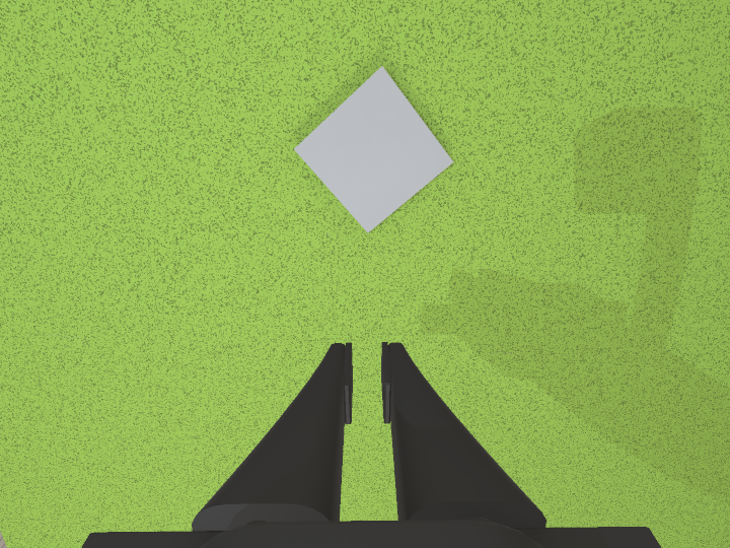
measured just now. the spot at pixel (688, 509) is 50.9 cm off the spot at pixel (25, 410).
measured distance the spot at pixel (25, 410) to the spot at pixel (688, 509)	50.9 cm.
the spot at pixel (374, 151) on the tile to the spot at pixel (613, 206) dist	14.2 cm.
